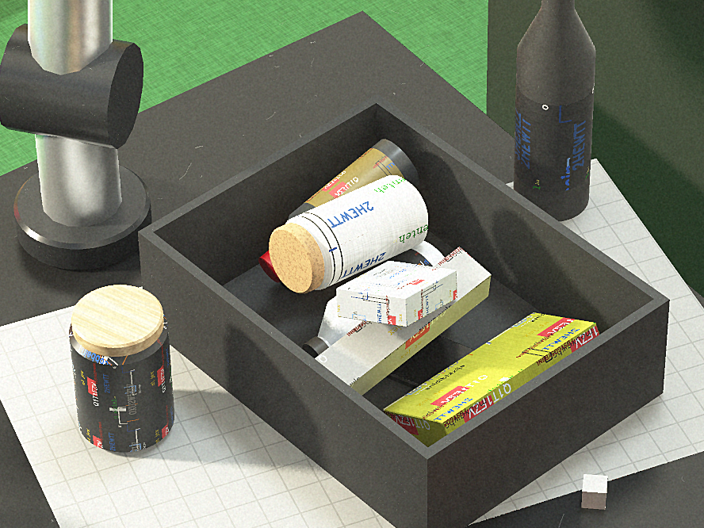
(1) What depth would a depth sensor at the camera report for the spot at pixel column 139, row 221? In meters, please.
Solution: 3.1 metres
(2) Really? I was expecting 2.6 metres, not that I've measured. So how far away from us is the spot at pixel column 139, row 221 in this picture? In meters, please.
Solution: 3.1 metres
